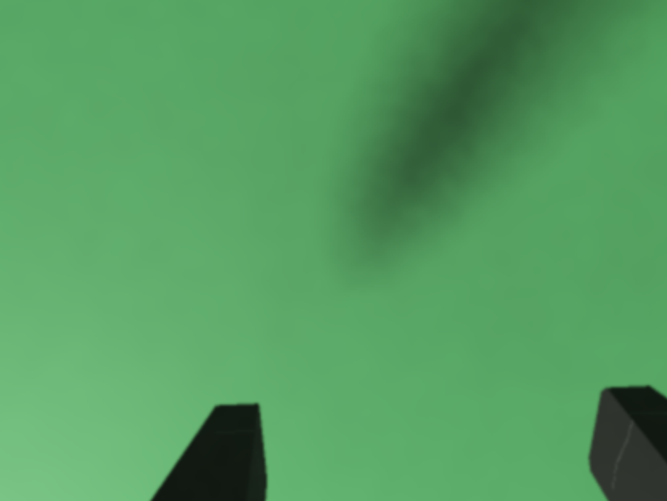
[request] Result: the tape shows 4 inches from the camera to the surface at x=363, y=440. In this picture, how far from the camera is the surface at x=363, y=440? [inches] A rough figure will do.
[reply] 4
